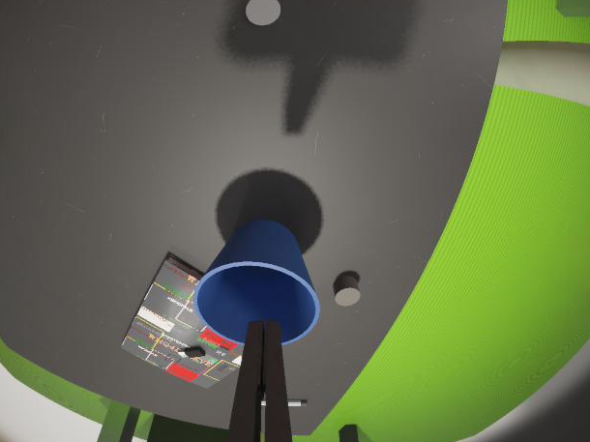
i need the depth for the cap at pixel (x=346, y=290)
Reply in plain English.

Approximately 25.2cm.

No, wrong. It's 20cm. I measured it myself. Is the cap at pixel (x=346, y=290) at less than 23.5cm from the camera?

yes

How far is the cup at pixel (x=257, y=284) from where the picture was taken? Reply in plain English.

The depth is 19.8cm.

